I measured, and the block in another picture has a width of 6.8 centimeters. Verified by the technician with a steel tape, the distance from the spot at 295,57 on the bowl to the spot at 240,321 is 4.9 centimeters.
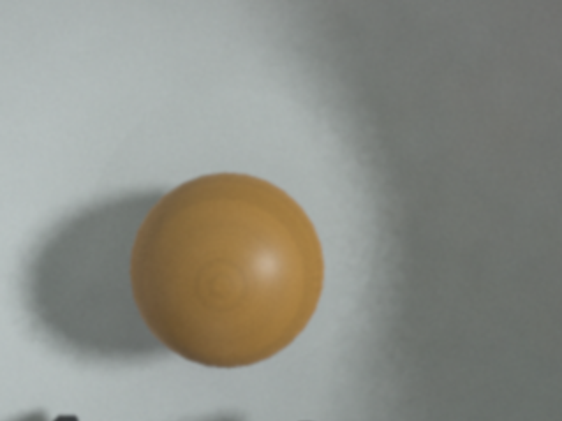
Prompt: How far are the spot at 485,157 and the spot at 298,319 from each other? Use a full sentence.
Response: As the crow flies, the spot at 485,157 to the spot at 298,319 is 4.2 centimeters.

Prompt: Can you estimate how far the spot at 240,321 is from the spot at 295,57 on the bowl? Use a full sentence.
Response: A straight line from the spot at 295,57 on the bowl to the spot at 240,321 would be 4.9 centimeters long.

